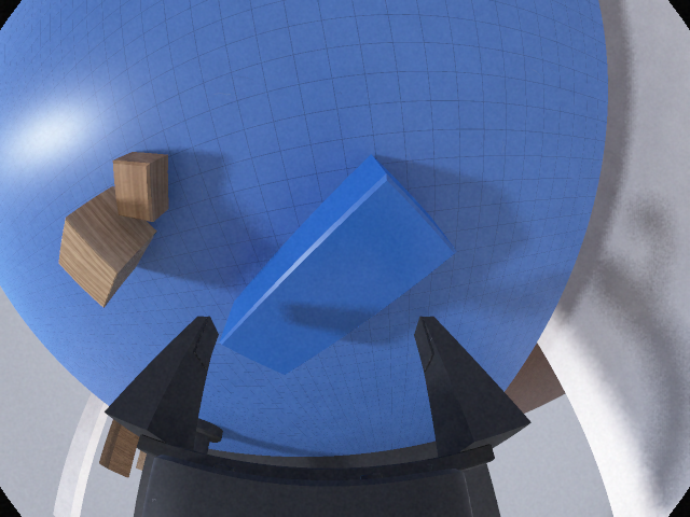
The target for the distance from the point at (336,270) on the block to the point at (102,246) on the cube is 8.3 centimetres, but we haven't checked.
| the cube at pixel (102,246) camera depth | 9.4 centimetres |
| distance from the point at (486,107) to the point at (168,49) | 16.8 centimetres |
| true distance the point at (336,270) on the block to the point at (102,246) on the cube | 12.6 centimetres |
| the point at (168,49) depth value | 7.7 centimetres |
